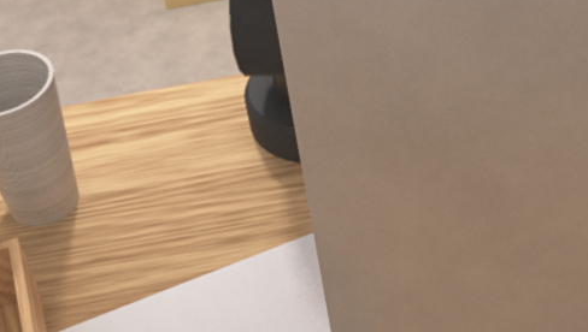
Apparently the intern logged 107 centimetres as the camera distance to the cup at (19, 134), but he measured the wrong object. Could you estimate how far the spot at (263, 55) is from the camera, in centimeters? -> 84 centimetres
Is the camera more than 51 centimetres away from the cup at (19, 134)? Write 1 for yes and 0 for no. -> 1
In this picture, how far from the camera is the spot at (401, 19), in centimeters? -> 41 centimetres
